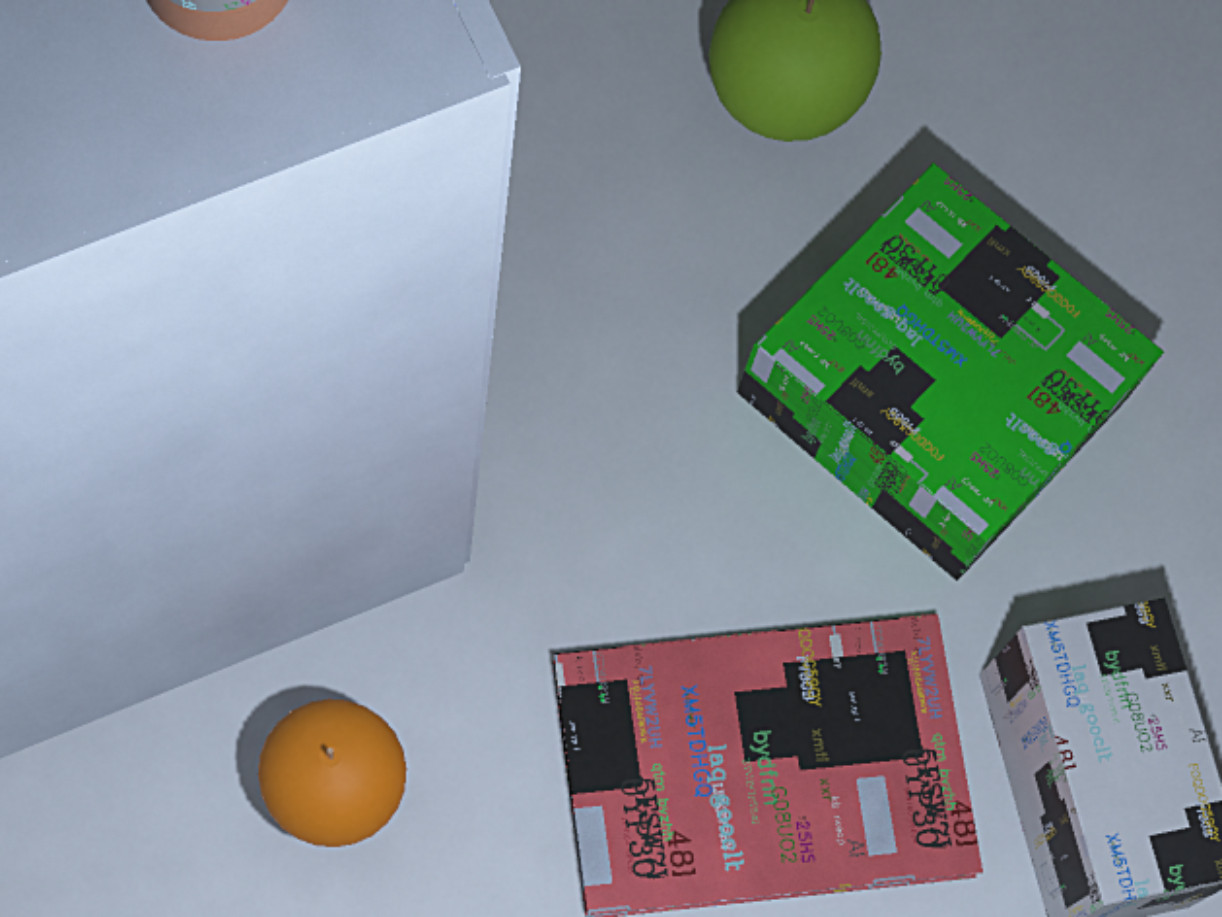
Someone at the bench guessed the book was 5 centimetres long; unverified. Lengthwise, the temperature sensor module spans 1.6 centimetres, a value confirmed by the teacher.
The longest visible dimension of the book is 17.3 centimetres.
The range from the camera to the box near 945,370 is 101.9 centimetres.
